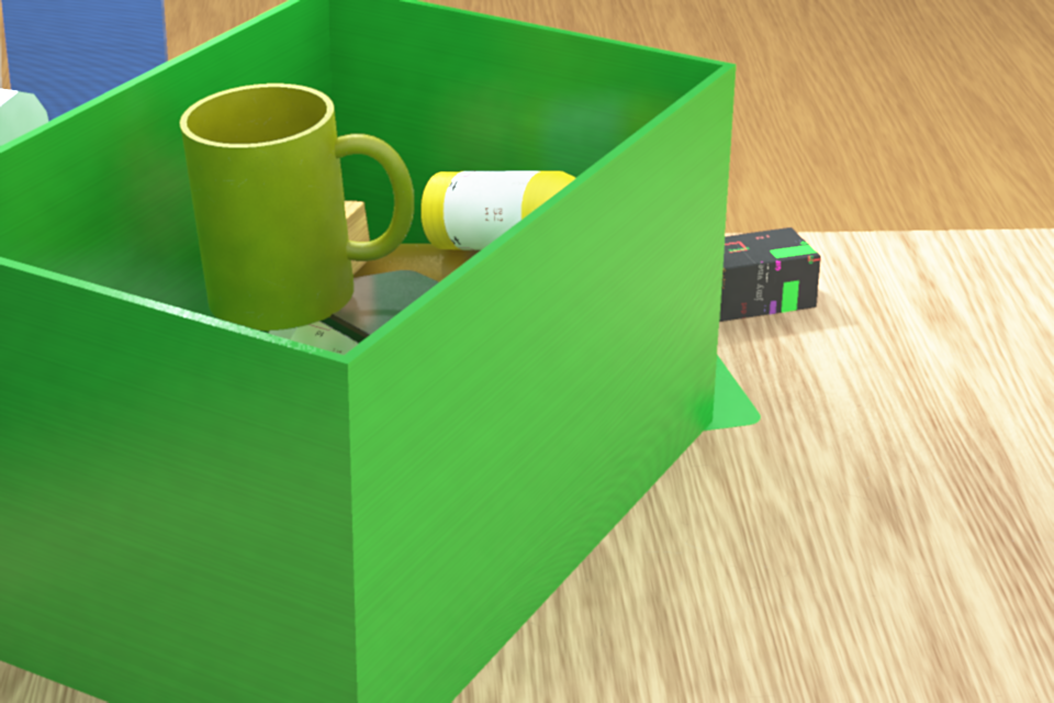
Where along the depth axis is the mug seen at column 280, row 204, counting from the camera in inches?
Roughly 41.2 inches from the viewpoint.
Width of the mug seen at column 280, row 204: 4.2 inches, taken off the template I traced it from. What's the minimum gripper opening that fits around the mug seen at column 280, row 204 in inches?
4.2 inches
